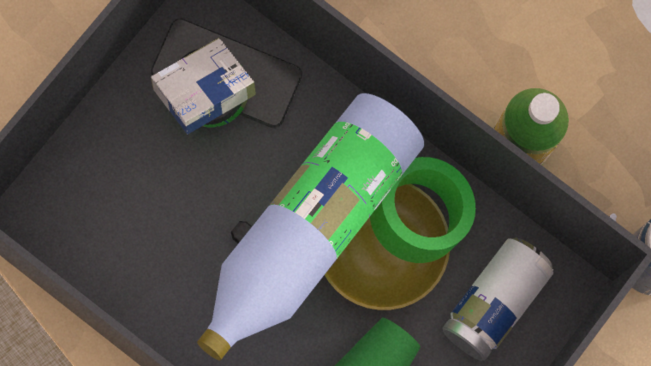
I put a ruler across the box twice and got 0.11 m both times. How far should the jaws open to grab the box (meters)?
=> 0.11 m
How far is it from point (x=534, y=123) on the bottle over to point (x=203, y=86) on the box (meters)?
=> 0.43 m
